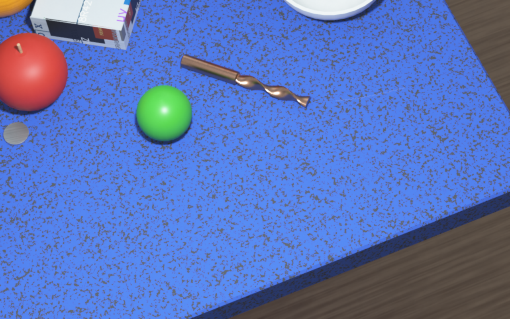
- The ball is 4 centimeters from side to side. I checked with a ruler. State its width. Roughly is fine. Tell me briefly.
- Using the given value, 4 centimeters.
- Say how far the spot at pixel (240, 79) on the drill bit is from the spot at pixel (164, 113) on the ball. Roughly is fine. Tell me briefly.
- Straight line: 8 centimeters.
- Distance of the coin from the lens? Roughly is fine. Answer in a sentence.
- It's 109 centimeters away.
